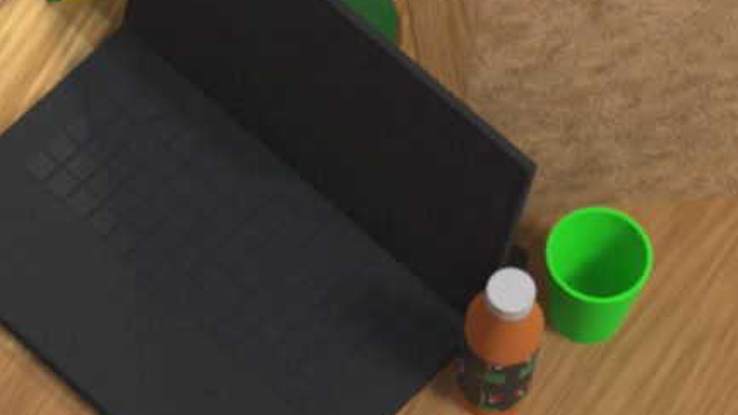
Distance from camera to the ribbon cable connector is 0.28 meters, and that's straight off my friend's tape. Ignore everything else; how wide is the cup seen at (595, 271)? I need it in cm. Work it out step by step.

Depth ≈ 329.8 cm
Edges: (548, 276), (646, 276)
Span in the image = 646 - 548 = 98 px
Focal length ≈ 5100 px
True span = depth × span in the image / focal length = 329.8 × 98 / 5100 = 6.3 cm
